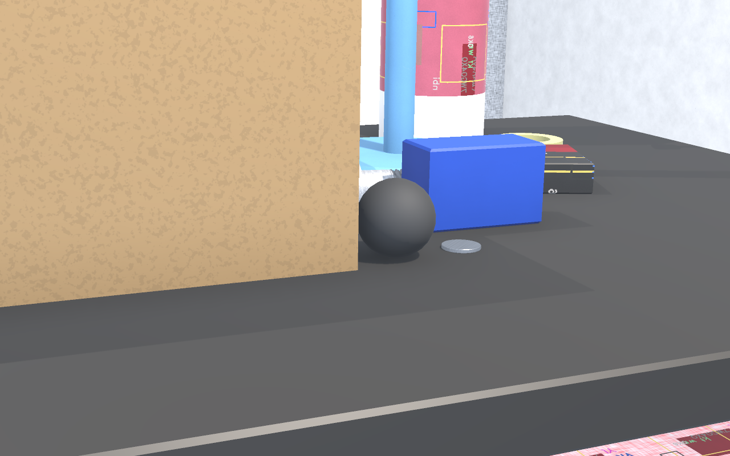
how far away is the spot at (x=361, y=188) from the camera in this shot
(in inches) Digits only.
23.9

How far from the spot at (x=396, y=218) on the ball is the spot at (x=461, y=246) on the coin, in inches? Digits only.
2.1

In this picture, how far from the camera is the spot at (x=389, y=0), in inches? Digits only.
28.3

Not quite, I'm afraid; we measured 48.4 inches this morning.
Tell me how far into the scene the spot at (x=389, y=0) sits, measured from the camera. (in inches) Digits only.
48.4

